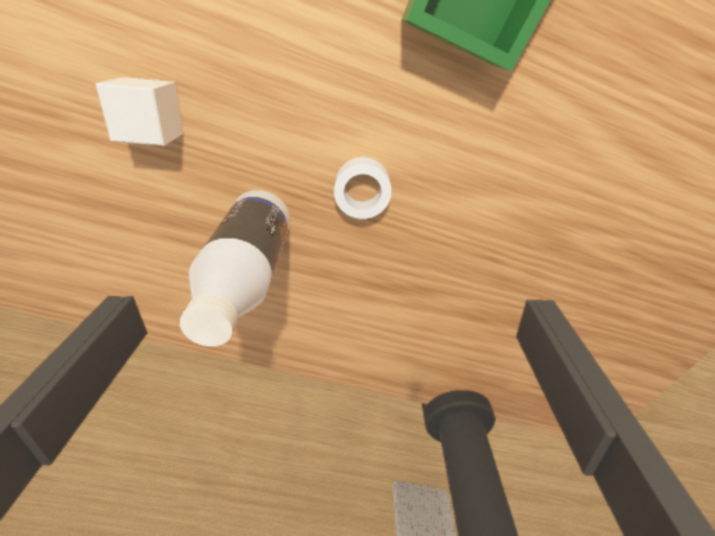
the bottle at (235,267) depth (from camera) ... 24cm
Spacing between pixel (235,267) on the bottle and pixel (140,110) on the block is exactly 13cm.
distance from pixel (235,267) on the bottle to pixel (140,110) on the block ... 13cm
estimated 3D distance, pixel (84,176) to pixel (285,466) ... 193cm
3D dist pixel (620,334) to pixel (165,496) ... 243cm
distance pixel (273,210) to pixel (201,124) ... 9cm
